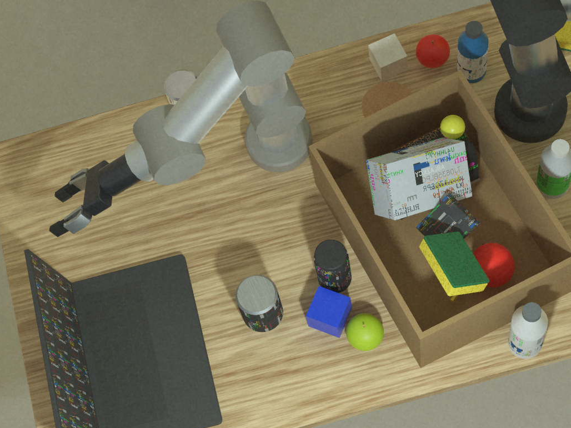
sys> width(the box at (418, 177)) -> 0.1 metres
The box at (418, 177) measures 0.1 metres across.
